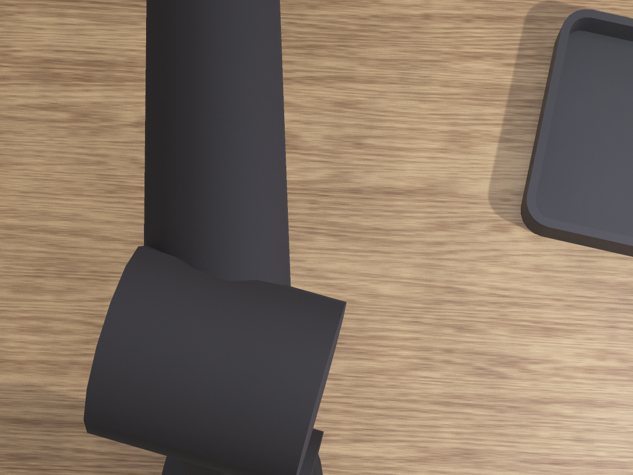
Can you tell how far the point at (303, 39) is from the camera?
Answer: 1.016 meters
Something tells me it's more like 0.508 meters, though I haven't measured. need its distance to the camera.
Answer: 1.016 meters
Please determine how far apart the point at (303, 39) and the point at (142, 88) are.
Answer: 0.115 meters
